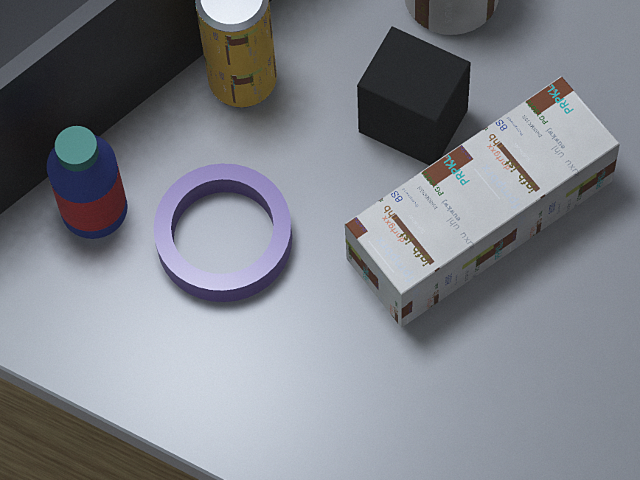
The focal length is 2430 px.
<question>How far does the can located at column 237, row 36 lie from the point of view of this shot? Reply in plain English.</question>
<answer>The depth at the can located at column 237, row 36 is 175cm.</answer>
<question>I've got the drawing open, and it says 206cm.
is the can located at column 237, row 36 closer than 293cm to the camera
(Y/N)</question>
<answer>Y.</answer>
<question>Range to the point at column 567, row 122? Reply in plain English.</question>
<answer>The camera is separated from the point at column 567, row 122 by 209cm.</answer>
